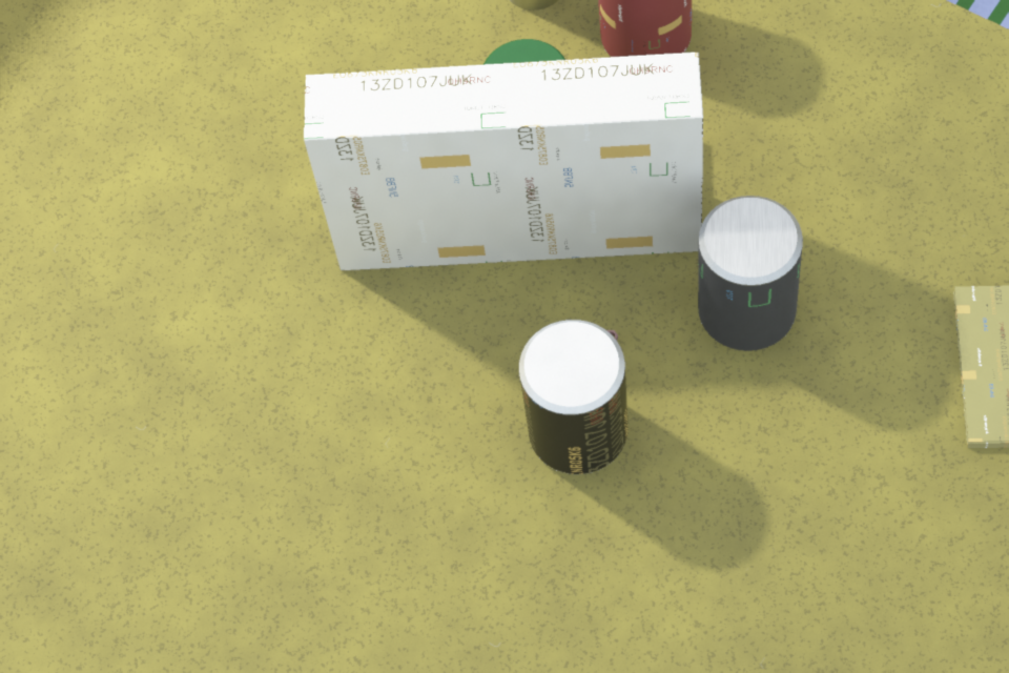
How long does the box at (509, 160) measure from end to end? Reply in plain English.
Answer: The true length of the box at (509, 160), not its pixel size, is 0.9 feet.
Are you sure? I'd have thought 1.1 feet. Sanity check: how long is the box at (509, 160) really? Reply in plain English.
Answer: The longest visible dimension of the box at (509, 160) is 0.9 feet.
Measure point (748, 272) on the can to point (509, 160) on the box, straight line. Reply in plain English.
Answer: The direct distance between point (748, 272) on the can and point (509, 160) on the box works out to 0.6 feet.
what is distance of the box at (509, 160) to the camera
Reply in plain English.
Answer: Measured from the camera, the box at (509, 160) is 5.2 feet away.
